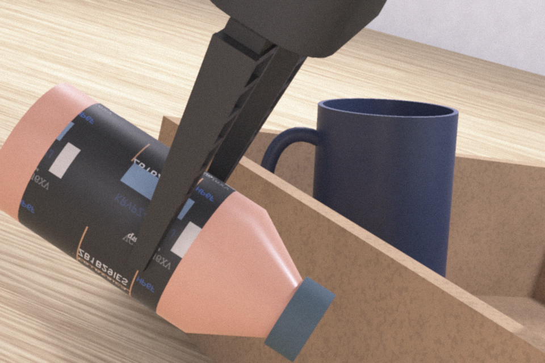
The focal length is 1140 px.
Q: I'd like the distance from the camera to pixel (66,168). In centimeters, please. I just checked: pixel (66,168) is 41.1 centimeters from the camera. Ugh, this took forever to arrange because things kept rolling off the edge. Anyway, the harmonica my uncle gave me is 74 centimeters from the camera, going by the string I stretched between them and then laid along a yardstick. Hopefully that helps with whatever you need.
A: 41.1 cm, going by the figure you gave.
